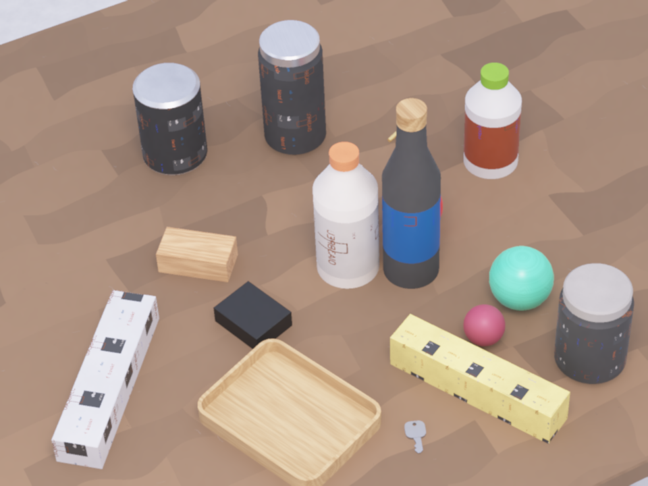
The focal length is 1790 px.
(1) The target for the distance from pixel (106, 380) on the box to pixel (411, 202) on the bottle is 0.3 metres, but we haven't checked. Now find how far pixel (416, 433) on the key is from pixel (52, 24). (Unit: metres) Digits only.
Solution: 2.09
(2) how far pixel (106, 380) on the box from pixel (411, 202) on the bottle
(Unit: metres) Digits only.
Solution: 0.35
